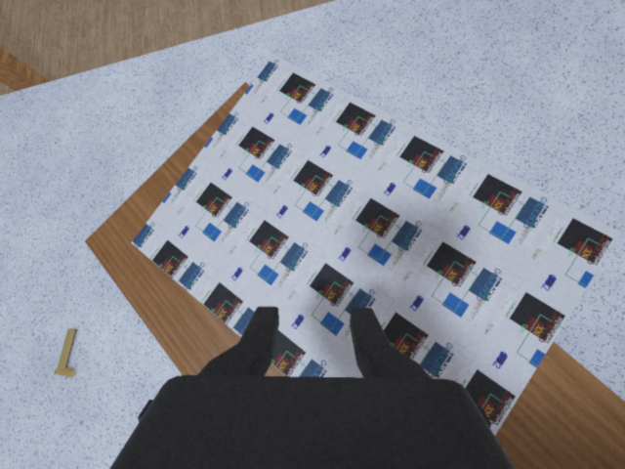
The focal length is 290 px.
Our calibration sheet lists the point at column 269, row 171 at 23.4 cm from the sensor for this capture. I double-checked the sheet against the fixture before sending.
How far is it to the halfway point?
11.7 cm
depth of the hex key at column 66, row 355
About 22.9 cm
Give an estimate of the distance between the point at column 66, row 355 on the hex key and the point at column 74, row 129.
About 20.9 cm
